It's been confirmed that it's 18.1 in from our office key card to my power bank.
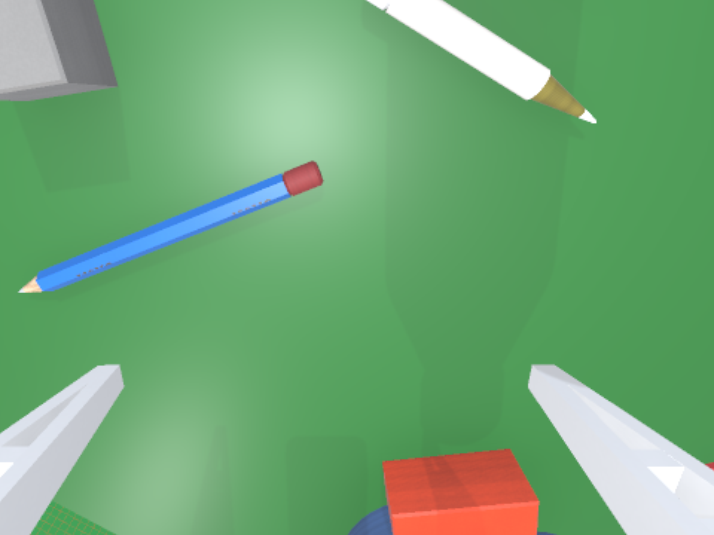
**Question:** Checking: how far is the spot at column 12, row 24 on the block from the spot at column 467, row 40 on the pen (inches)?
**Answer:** 4.9 in

